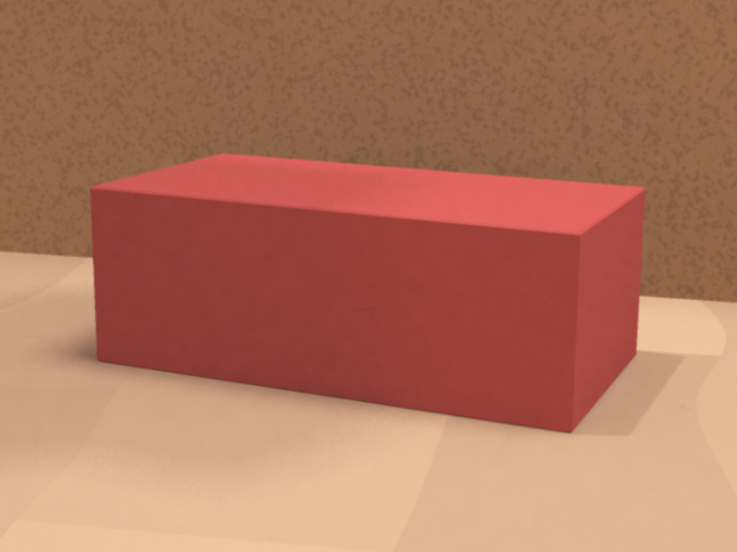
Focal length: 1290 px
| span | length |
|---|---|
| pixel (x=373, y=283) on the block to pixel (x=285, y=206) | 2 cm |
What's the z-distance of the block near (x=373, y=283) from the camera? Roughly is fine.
around 21 cm
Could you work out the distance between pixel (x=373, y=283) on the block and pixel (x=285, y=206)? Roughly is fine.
2 cm
